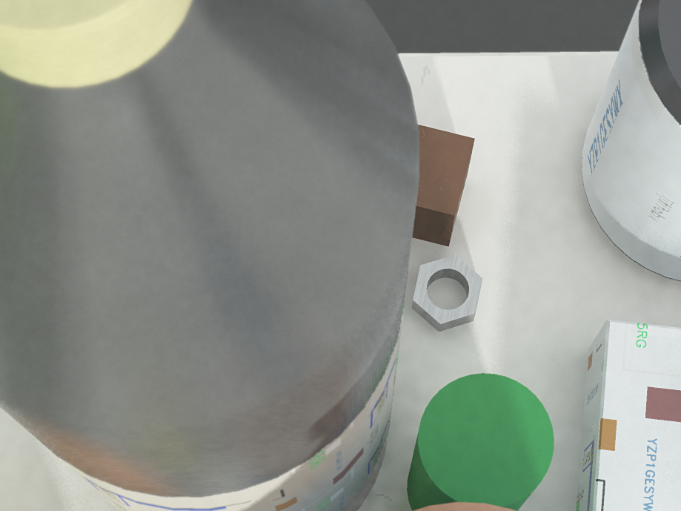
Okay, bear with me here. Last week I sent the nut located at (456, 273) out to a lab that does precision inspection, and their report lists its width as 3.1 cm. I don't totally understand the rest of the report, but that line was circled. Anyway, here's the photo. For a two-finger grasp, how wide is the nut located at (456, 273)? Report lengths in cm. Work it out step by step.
Actual span = 3.1 cm (from the question)
Answer: 3.1 cm
